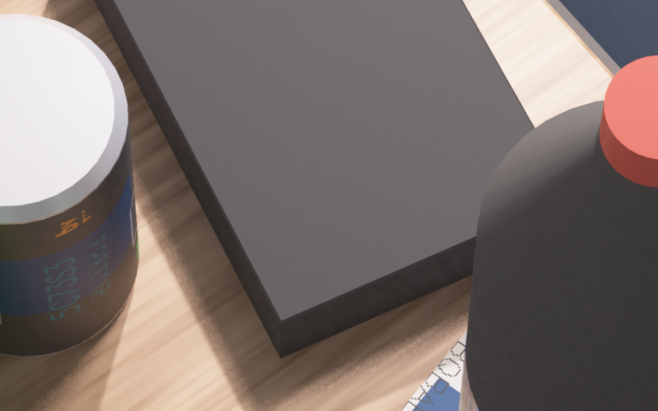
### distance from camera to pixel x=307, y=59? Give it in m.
1.32 meters

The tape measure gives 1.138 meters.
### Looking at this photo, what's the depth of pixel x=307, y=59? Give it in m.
1.138 meters

